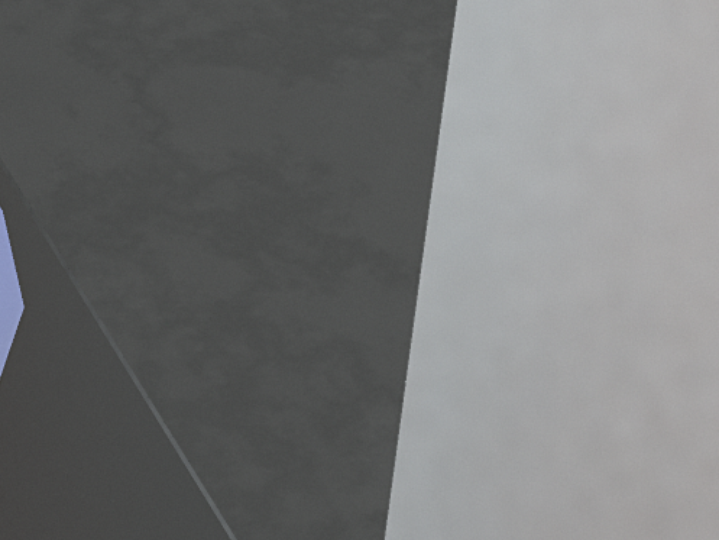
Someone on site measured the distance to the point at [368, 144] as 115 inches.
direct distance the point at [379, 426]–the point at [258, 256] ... 7.9 inches.
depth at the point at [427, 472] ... 50.7 inches.
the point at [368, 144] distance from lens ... 115 inches.
